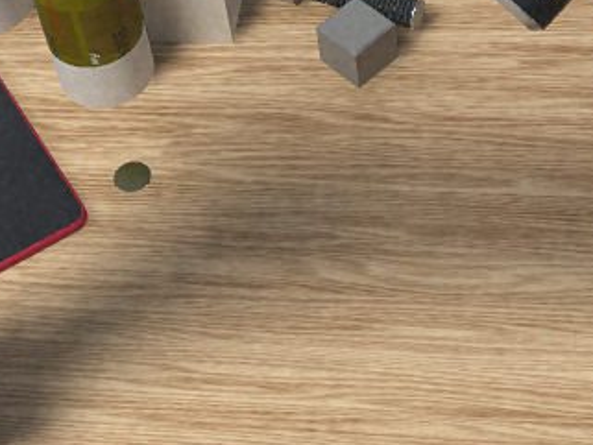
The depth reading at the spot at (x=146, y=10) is 1.099 meters.
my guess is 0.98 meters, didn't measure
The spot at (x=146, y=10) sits 1.099 meters from the camera.
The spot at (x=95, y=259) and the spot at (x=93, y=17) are 0.139 meters apart.
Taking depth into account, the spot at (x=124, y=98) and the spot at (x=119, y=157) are 0.042 meters apart.
